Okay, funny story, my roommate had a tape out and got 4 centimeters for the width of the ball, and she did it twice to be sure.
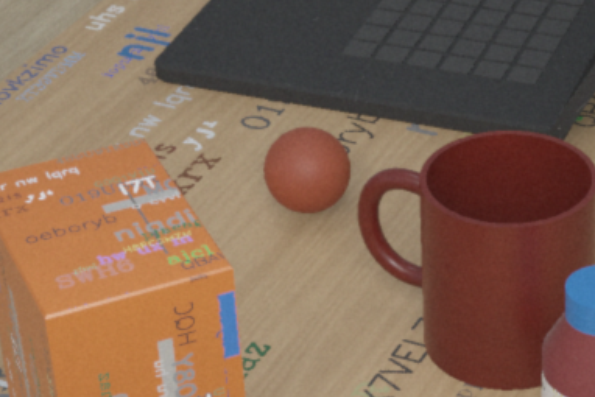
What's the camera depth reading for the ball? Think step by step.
True span = 4.0 cm, as given
Edges: (264, 169), (349, 169)
Apparent span = 349 - 264 = 85 px
Focal length ≈ 2050 px
Distance from the camera = focal length · true span / apparent span = 2050 · 4.0 / 85 = 96.5 cm
